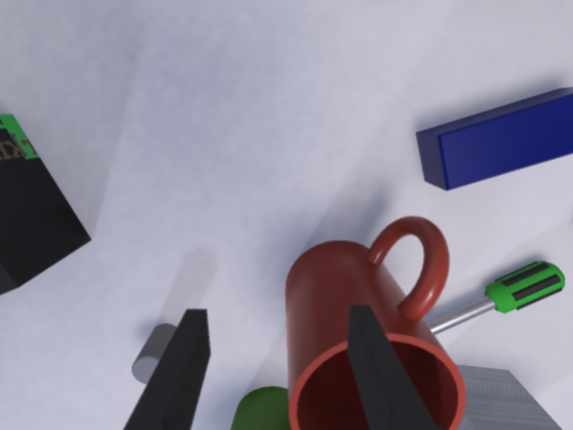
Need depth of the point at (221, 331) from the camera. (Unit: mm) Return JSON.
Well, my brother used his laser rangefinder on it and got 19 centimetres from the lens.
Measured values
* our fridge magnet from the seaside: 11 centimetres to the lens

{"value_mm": 190}

